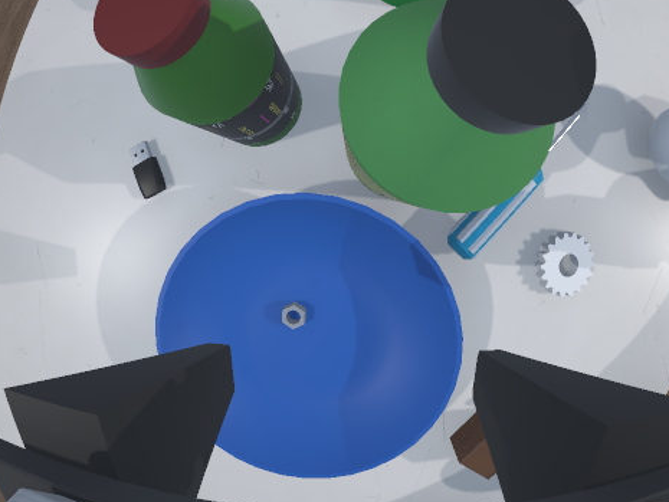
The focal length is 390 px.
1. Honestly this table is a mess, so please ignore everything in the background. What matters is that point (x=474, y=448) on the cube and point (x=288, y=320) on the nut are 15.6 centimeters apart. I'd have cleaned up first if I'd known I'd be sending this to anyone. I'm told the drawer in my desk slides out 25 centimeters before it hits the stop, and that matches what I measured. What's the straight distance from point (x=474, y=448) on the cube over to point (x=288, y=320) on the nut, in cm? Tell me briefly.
15.6 cm
